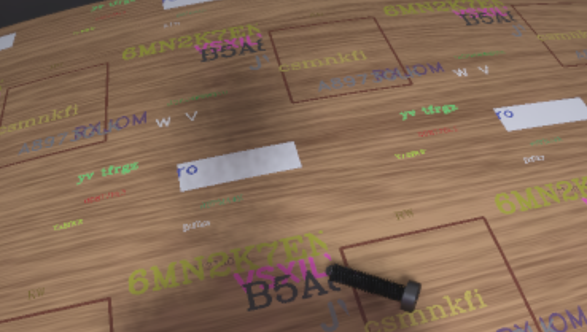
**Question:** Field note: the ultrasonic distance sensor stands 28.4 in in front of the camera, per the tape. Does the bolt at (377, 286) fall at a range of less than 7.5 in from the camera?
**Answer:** no

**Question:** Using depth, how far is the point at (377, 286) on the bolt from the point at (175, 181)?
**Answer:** 5.4 in

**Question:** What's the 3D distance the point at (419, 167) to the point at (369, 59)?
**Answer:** 4.3 in

